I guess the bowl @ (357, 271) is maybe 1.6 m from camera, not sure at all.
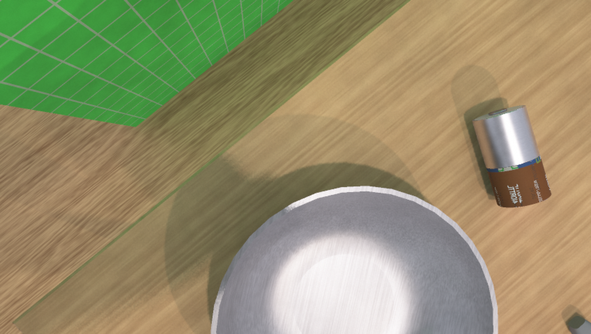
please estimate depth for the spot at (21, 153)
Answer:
about 1.026 m
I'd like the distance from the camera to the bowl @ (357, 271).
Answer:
about 0.28 m
